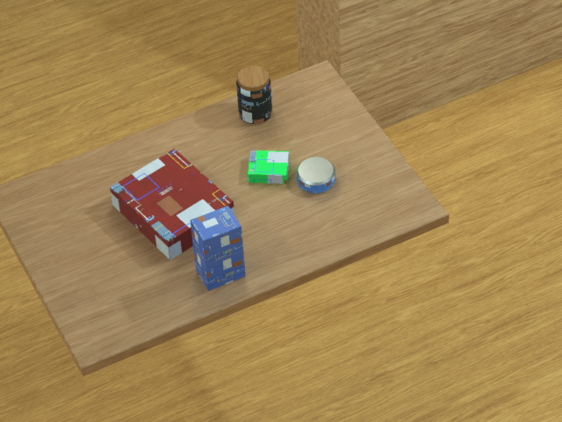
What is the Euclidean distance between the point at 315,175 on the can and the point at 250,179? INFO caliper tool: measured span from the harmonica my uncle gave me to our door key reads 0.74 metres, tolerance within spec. Around 0.15 metres
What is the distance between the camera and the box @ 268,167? Around 3.95 metres
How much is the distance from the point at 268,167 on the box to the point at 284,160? Around 0.04 metres
